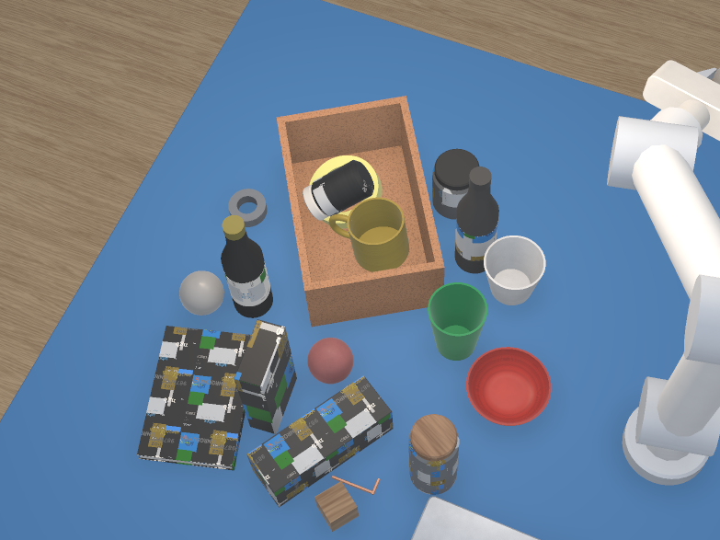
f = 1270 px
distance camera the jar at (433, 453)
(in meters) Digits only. 1.63
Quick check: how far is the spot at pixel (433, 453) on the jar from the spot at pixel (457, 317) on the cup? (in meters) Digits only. 0.29
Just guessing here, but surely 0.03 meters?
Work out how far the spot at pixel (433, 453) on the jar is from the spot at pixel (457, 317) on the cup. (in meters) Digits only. 0.29
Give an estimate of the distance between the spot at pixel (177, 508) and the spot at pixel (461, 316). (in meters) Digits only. 0.49
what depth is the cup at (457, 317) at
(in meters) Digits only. 1.86
